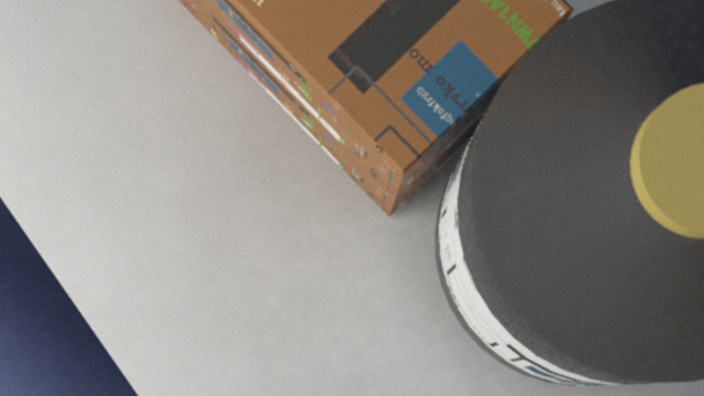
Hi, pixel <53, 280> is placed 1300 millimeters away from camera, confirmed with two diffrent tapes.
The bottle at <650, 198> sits 559 millimeters from the camera.
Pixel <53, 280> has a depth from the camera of 1300 millimeters.
